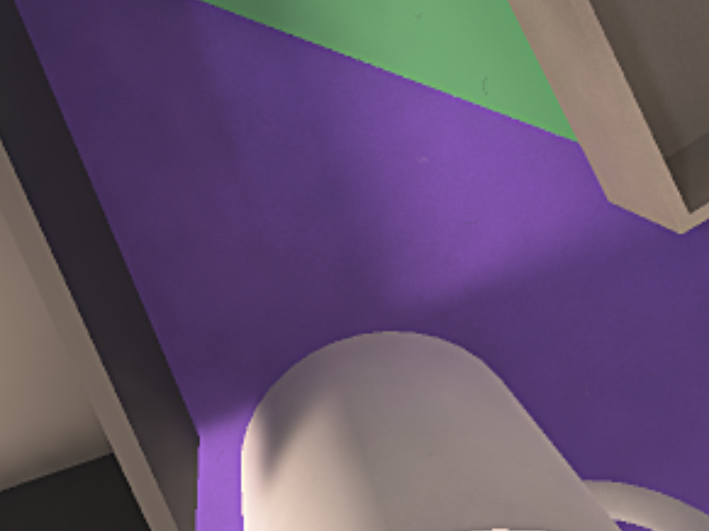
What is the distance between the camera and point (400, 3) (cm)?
about 21.8 centimeters

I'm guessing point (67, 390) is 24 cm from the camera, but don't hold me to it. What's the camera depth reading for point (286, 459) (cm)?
about 19.8 centimeters

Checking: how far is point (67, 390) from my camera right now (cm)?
about 22.6 centimeters

